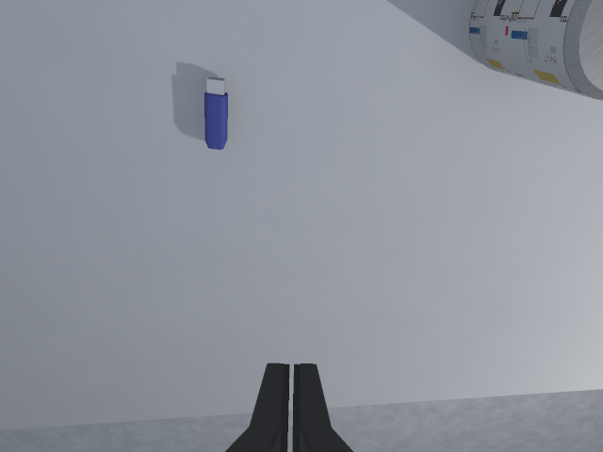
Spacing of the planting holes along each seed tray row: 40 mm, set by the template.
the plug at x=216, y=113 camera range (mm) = 267
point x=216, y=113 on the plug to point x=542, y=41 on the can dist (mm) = 204
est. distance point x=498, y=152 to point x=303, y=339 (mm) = 278
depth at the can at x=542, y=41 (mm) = 183
